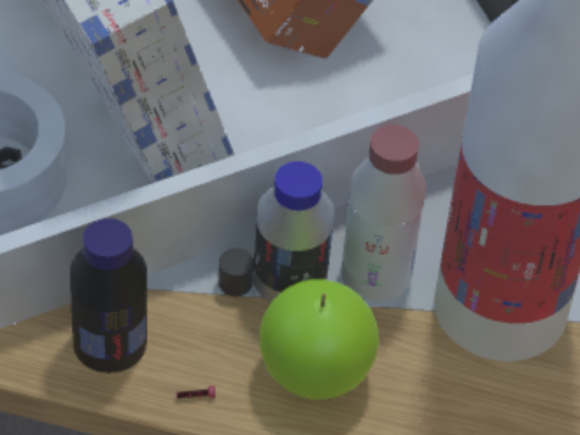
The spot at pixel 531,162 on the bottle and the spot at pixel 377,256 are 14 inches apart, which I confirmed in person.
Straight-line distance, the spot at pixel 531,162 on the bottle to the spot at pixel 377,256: 14 inches.
